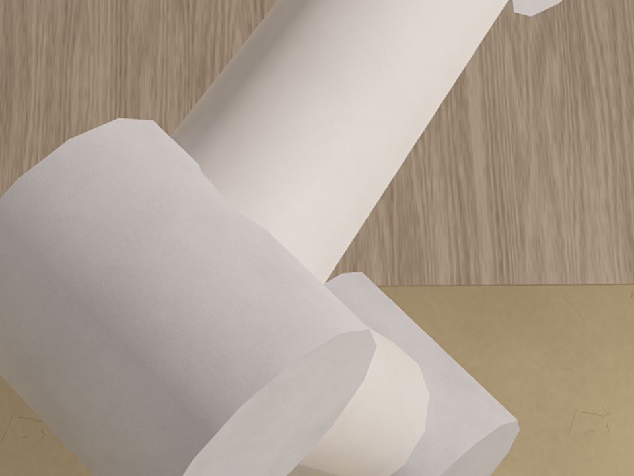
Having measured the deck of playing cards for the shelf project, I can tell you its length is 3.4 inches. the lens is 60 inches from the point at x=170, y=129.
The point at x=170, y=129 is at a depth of 60 inches.
